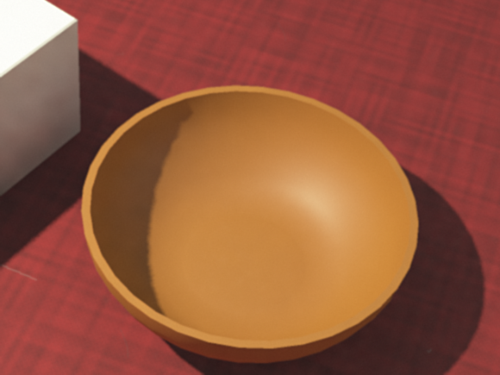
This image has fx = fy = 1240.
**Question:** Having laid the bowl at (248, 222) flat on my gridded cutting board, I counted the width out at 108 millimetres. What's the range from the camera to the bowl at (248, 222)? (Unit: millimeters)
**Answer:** 439 millimetres

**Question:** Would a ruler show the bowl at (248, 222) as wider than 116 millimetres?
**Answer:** No

